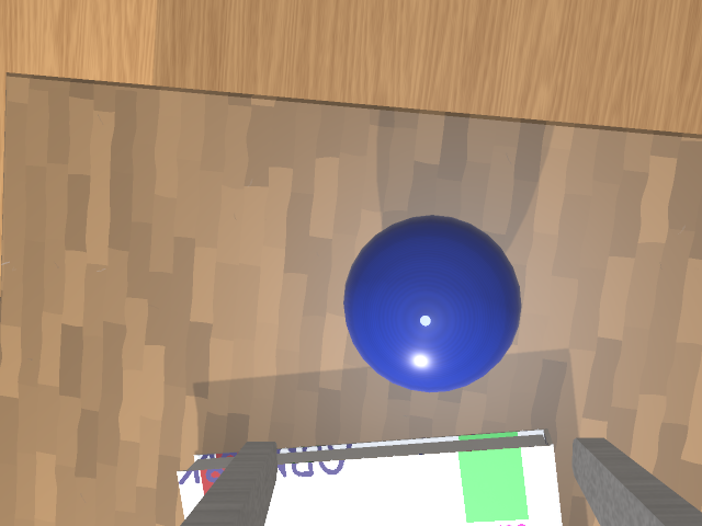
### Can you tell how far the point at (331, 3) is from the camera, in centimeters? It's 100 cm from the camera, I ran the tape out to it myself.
100

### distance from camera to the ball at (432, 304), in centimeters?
19.5

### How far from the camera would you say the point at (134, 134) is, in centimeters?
27.6

